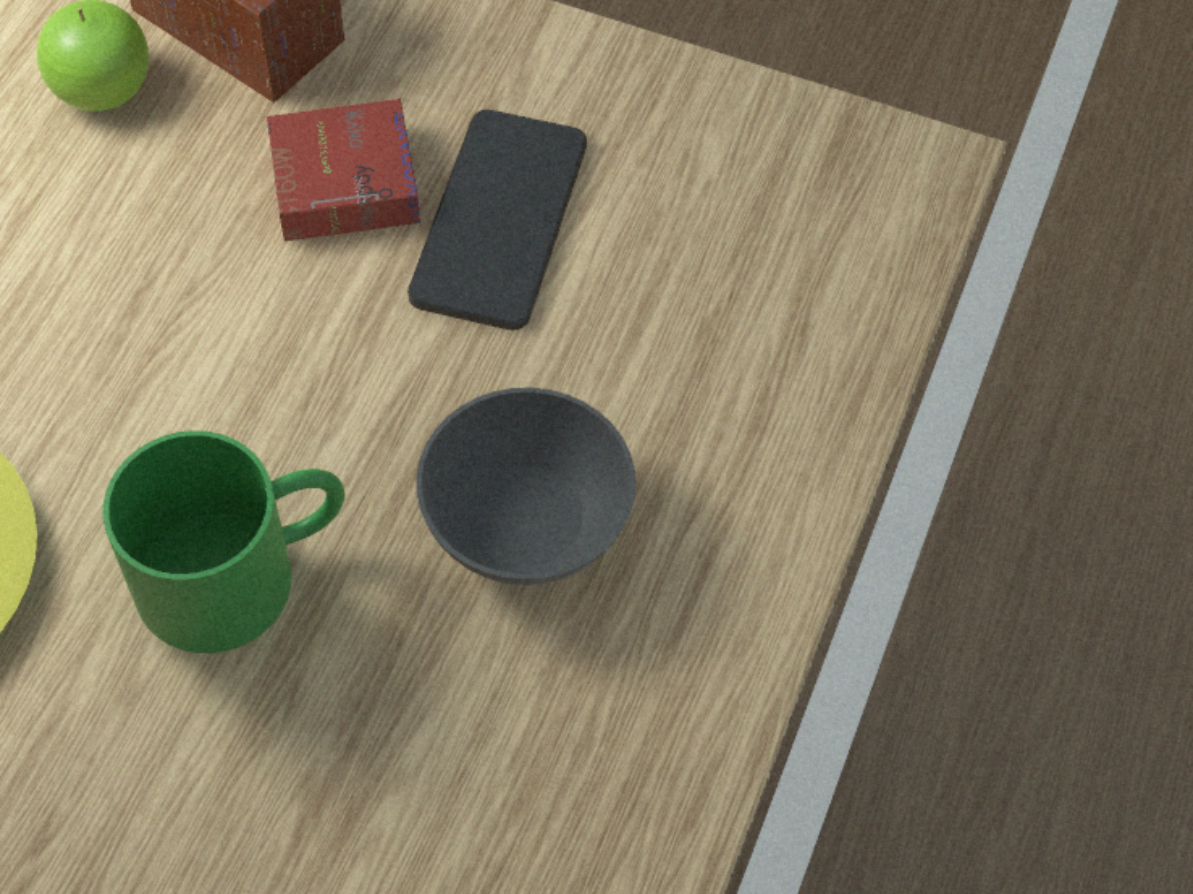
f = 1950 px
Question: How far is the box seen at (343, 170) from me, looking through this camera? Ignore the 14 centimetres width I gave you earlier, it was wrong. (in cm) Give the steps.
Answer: Actual size ≈ 8.0 cm
Edges: (276, 178), (410, 160)
Size in pixels = sqrt((410 - 276)^2 + (178 - 160)^2) = 135 px
Depth = focal length * actual size / size in pixels = 1950 * 8.0 / 135 = 115.6 cm
